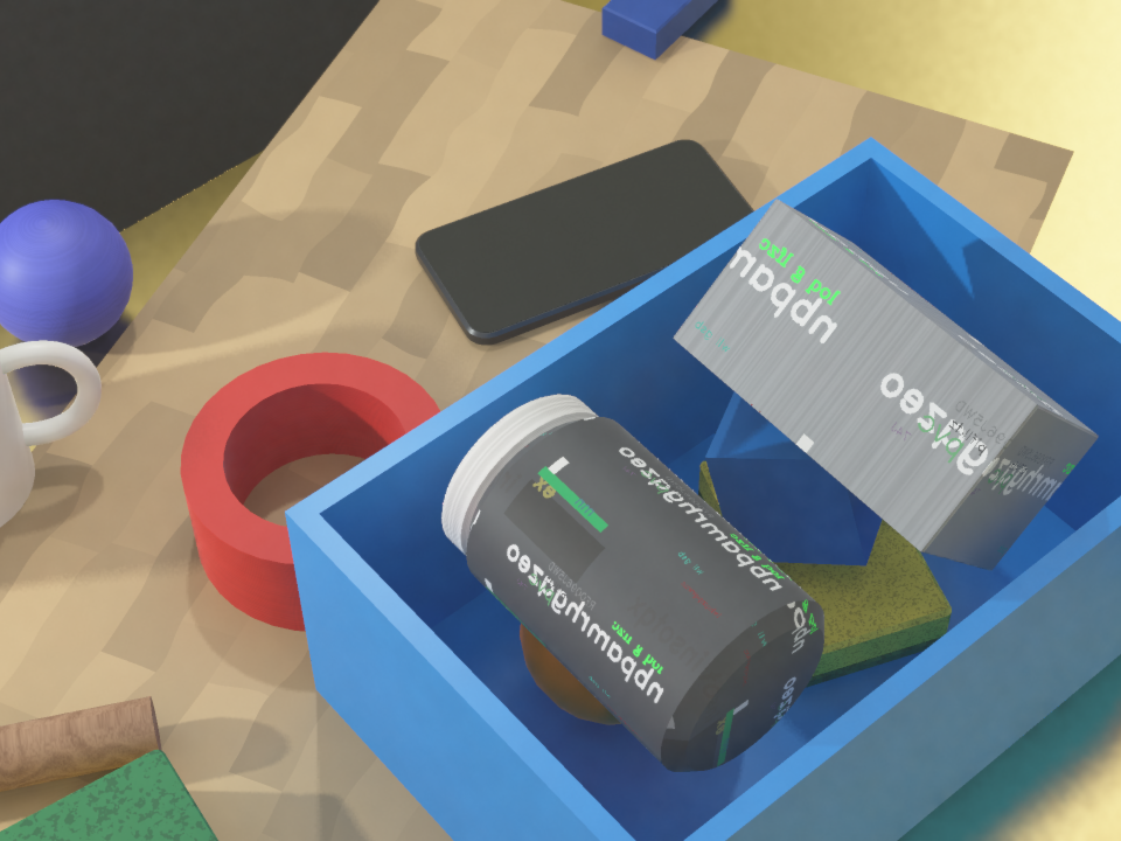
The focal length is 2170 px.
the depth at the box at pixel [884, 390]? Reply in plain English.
Close to 0.77 meters.

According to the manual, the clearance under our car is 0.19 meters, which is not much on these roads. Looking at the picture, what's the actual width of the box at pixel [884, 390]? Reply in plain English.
My estimate is 0.07 meters.

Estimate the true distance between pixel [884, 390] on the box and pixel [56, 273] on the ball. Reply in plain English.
It comes to 0.38 meters.

